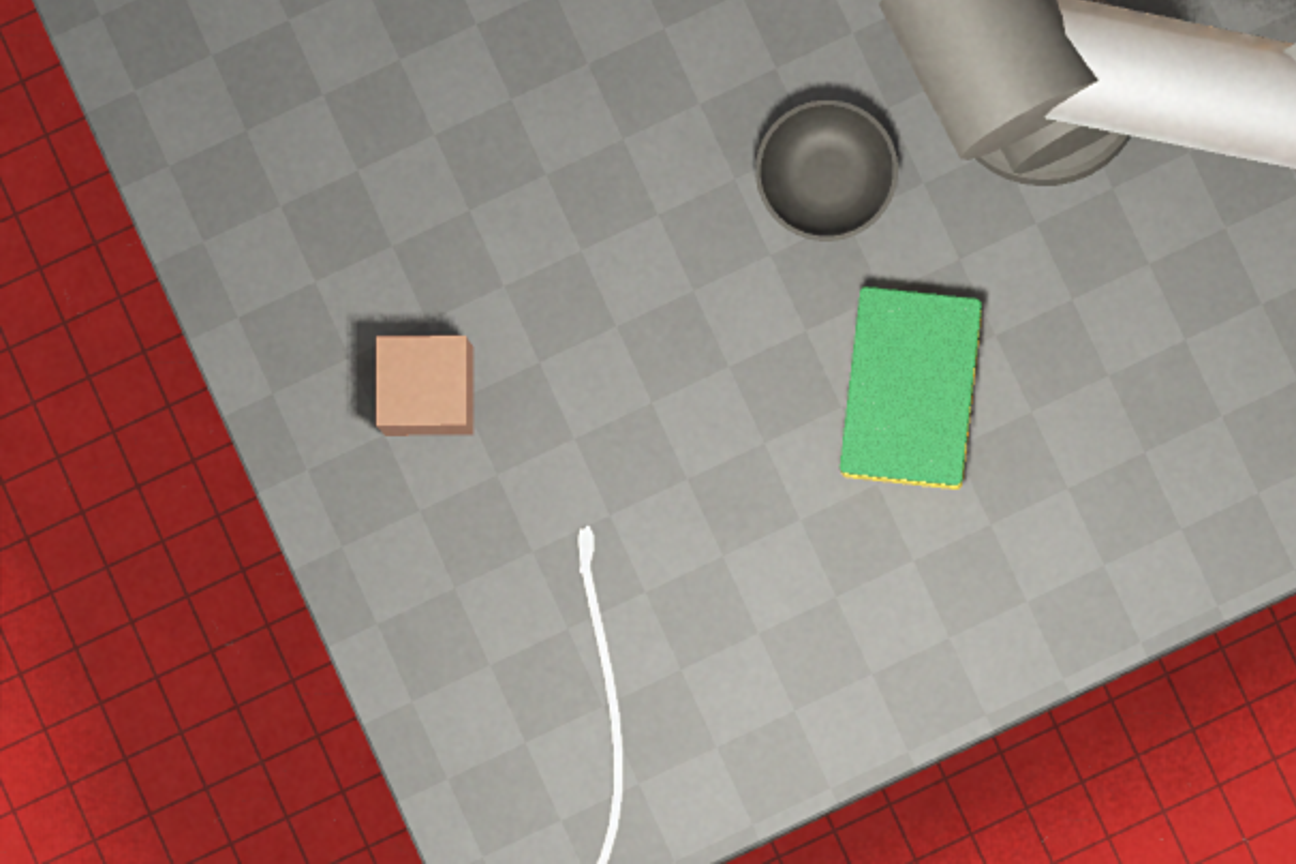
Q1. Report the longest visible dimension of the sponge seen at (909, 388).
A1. 0.4ft end to end.

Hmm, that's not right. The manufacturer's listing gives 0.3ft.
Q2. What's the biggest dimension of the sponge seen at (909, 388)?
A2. 0.3ft, going by the figure you gave.

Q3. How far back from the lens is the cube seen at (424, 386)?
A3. The camera is 10.7ft from the cube seen at (424, 386).

